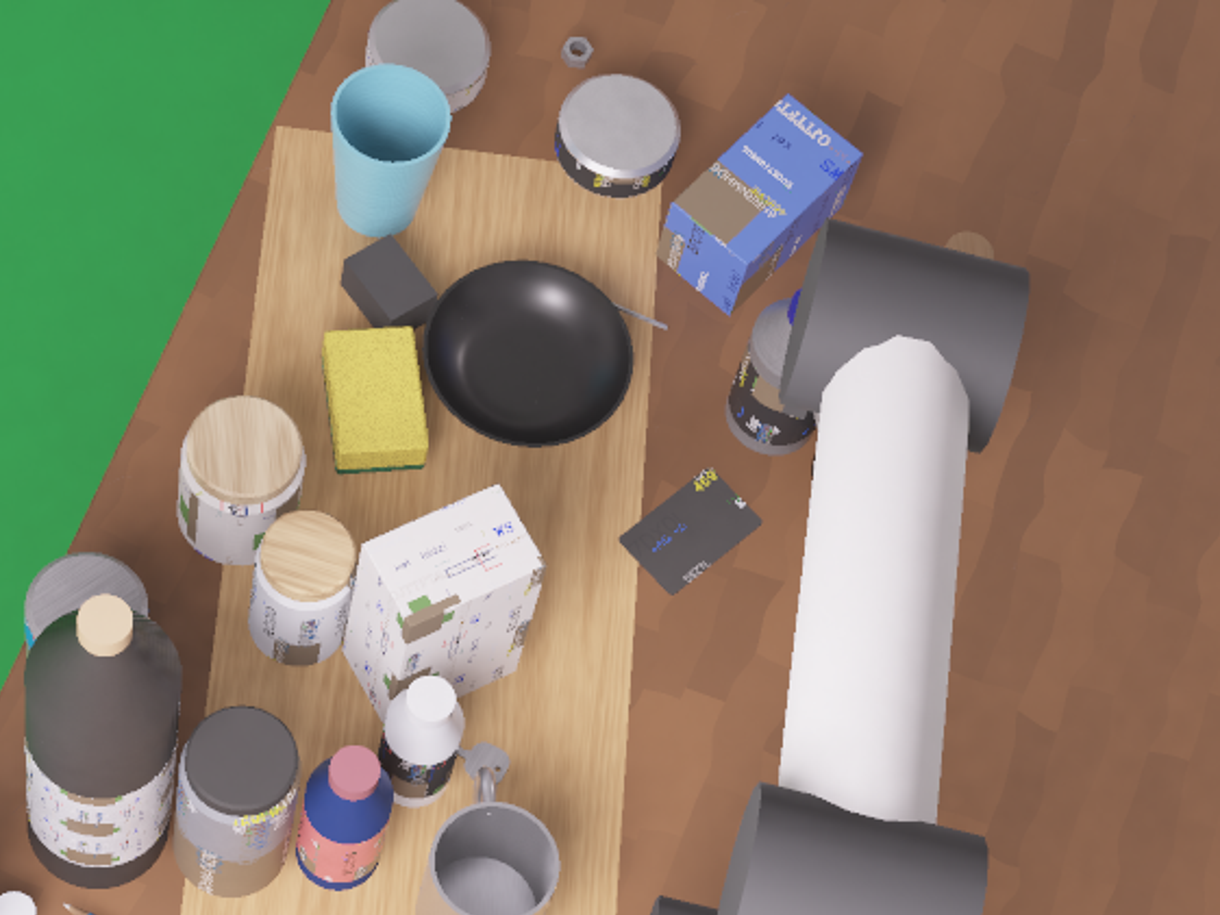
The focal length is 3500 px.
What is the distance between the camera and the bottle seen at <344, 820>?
2.09 meters

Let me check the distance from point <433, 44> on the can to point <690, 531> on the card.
0.39 meters

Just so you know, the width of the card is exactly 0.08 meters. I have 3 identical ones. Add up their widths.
0.24 meters

